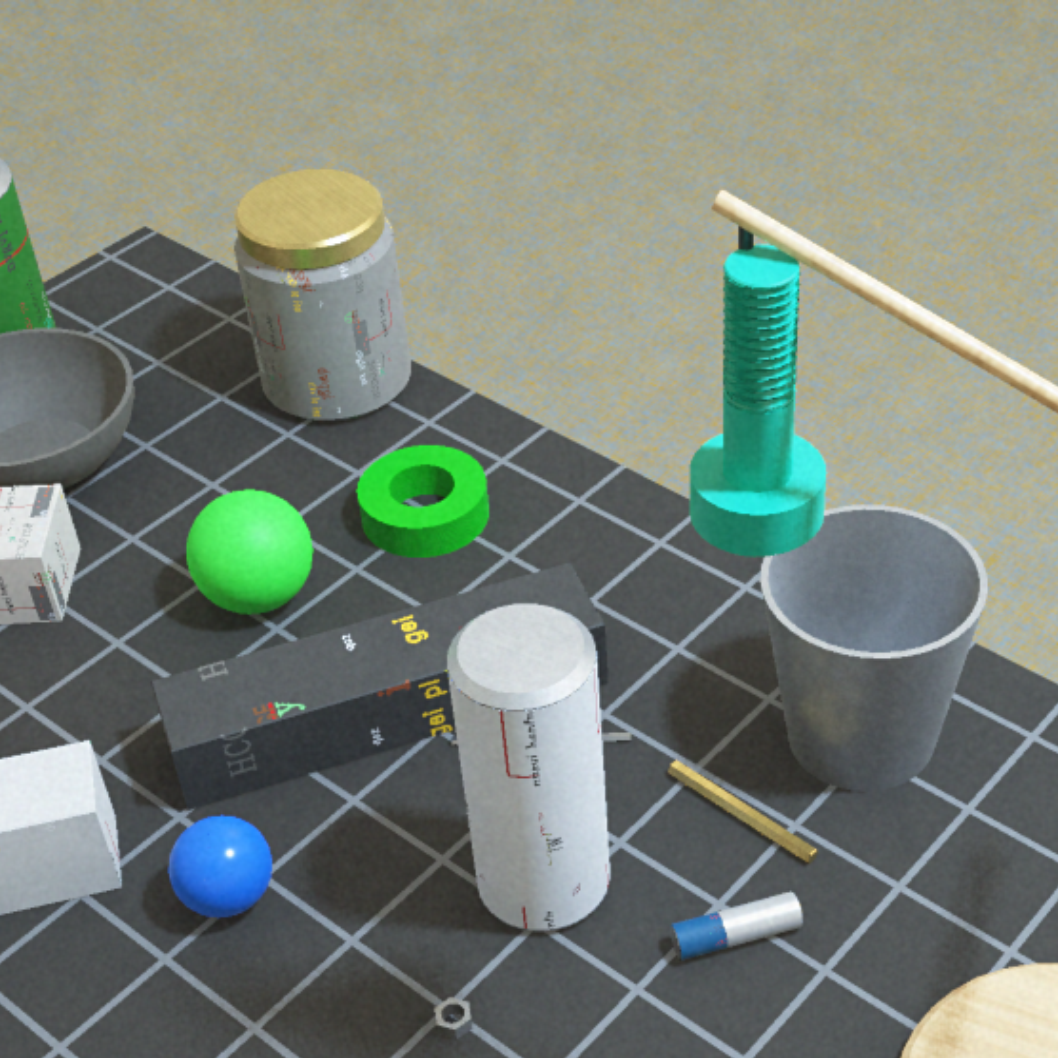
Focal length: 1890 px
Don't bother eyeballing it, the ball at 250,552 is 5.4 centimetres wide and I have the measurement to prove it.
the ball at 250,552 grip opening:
5.4 centimetres.
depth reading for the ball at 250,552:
83.4 centimetres.
